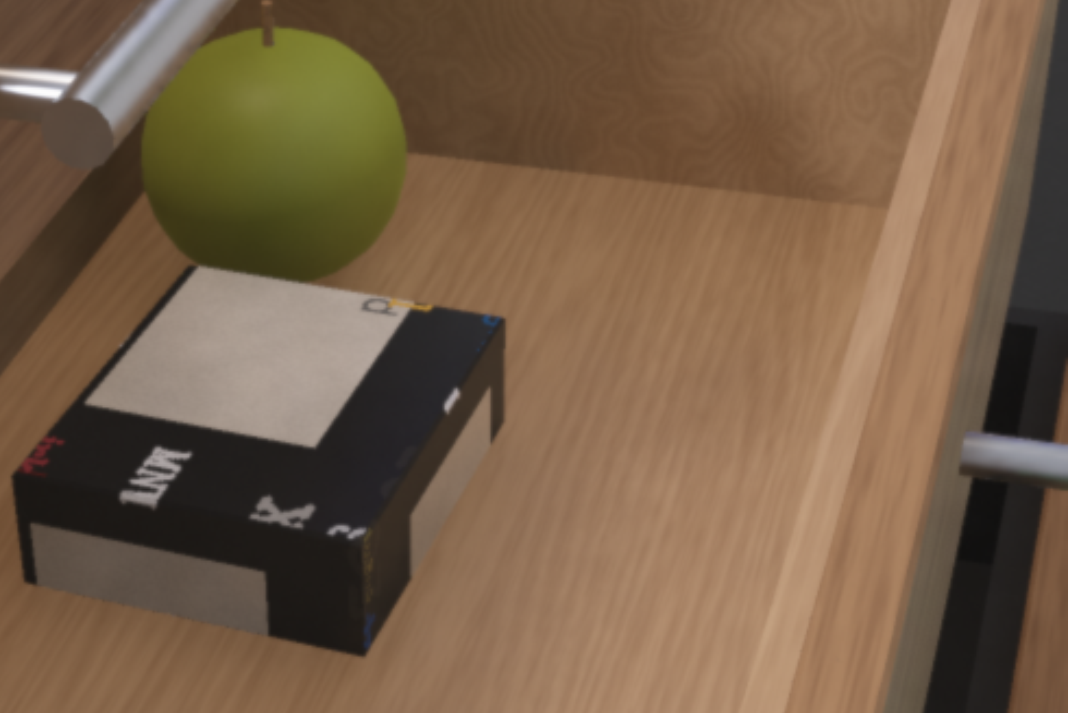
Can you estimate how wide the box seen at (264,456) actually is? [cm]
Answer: Around 8.1 centimetres.
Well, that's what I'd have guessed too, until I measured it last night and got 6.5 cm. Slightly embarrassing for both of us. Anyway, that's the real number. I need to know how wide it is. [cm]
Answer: 6.5 centimetres.
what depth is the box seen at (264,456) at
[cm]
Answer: Around 39.8 centimetres.
